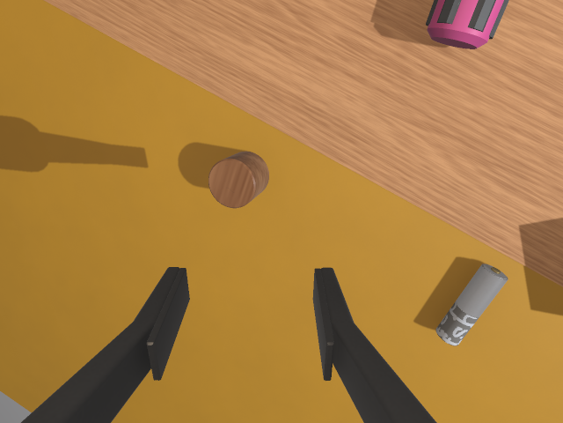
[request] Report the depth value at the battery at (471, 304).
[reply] 7.8 in
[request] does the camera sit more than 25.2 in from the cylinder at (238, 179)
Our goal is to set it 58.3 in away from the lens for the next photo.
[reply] no
